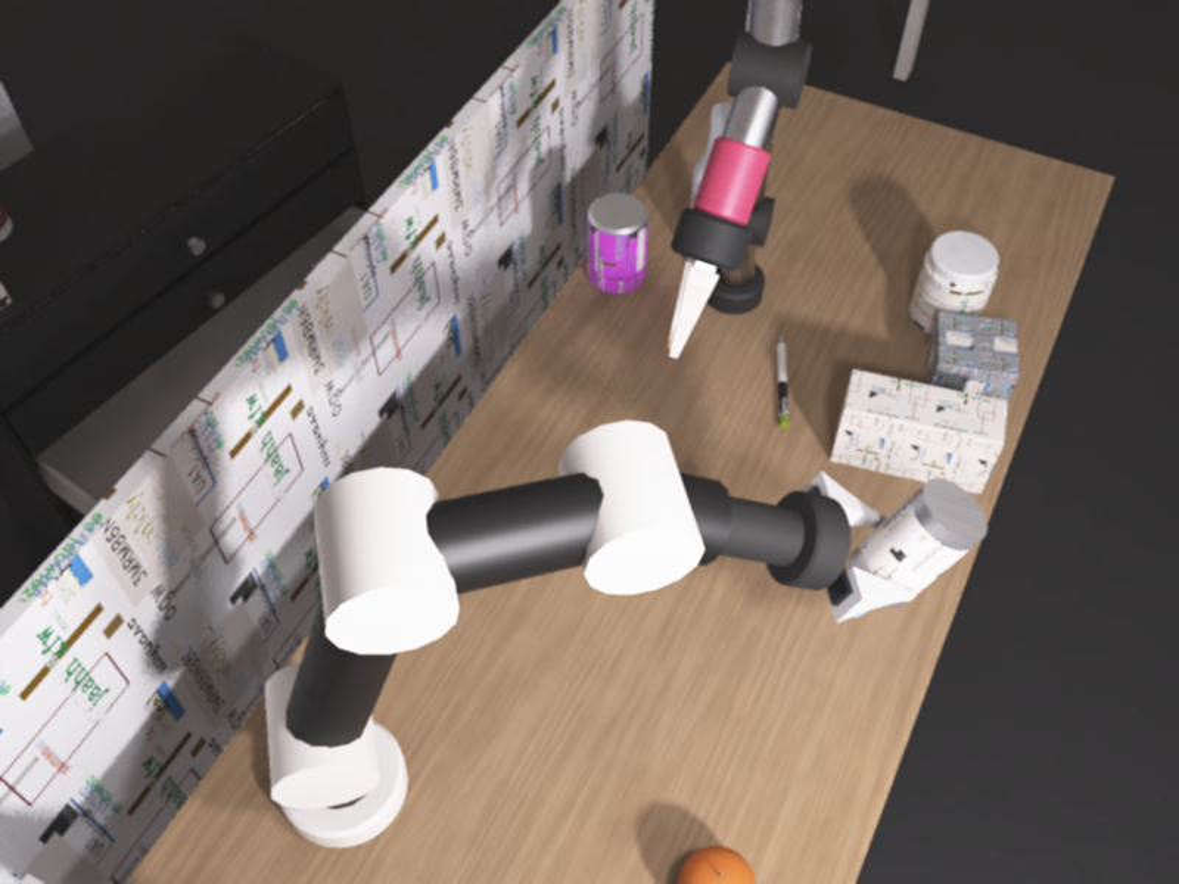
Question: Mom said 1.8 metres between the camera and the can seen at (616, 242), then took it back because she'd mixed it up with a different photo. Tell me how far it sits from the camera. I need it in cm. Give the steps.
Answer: Physical size: about 12.3 cm
Endpoints: (618, 193), (618, 292)
Apparent size = 292 - 193 = 99 px
Focal length: about 1160 px
Depth = focal length * physical size / apparent size = 1160 * 12.3 / 99 = 144.1 cm
